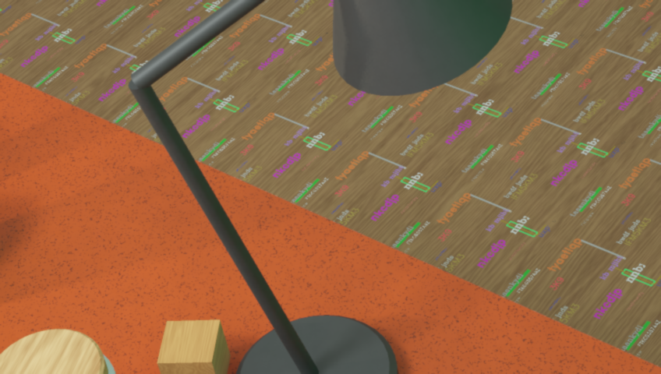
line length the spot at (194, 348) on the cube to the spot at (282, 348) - 64 millimeters
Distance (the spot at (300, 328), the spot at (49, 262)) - 236 millimeters
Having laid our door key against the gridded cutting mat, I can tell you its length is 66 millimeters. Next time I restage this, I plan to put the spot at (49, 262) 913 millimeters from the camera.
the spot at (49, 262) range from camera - 1306 millimeters
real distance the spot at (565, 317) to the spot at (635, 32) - 619 millimeters
